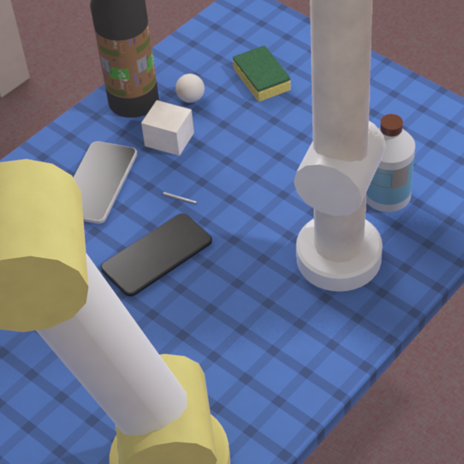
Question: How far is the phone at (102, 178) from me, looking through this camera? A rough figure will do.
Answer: 167 centimetres

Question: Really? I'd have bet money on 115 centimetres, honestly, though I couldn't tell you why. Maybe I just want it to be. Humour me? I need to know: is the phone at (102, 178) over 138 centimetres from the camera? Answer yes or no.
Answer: yes

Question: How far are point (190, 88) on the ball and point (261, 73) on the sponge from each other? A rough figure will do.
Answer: 11 centimetres

